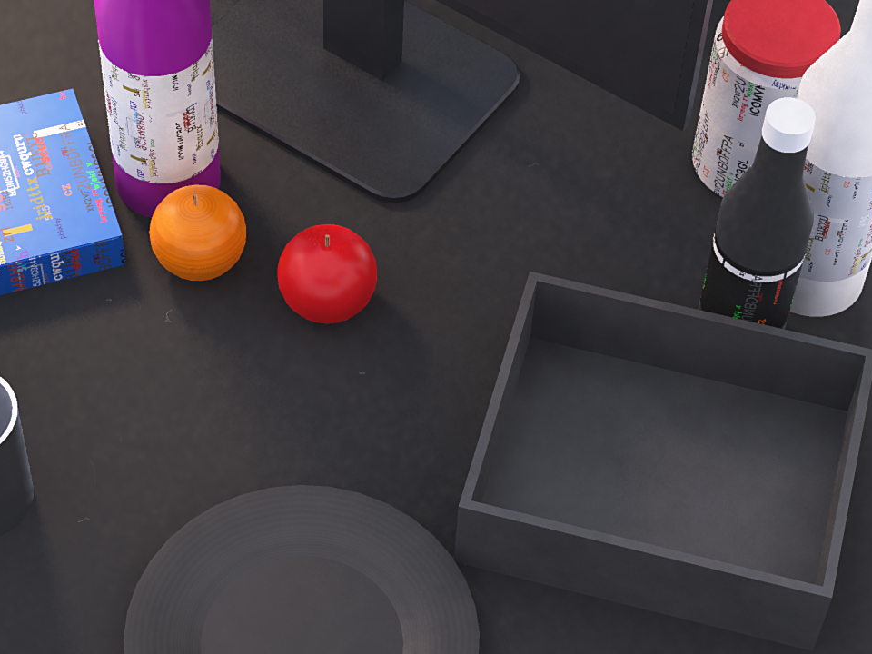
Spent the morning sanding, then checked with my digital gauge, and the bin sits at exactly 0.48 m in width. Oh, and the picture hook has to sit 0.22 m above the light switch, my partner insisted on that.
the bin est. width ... 0.48 m
